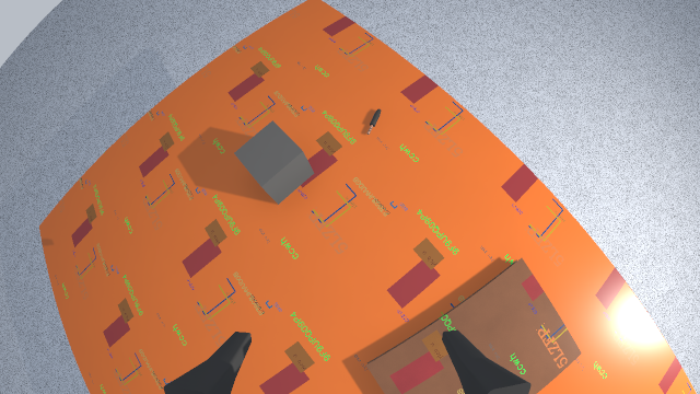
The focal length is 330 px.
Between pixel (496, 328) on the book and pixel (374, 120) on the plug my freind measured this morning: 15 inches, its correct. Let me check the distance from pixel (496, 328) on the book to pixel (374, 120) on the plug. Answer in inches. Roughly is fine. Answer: 15
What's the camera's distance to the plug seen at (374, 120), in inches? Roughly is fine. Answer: 22
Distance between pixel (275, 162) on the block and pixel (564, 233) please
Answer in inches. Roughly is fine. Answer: 18
